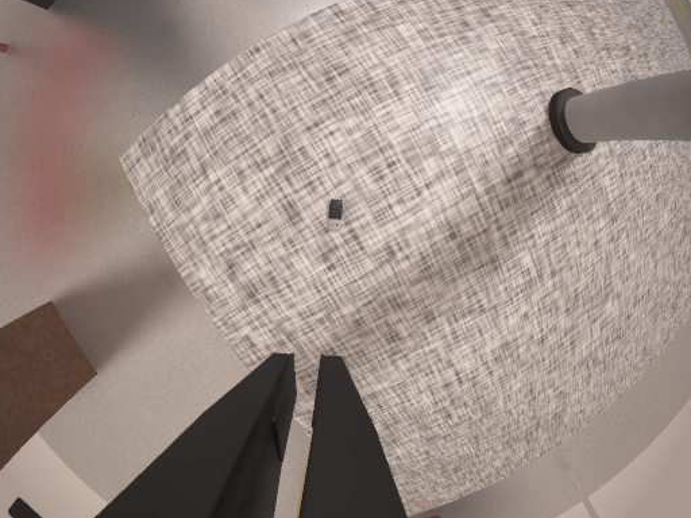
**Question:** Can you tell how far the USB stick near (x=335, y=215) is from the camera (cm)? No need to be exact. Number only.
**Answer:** 30

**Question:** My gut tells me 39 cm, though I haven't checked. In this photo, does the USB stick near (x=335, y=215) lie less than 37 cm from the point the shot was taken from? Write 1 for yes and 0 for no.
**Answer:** 1

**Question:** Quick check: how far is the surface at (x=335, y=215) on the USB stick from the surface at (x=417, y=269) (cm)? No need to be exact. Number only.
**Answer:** 11

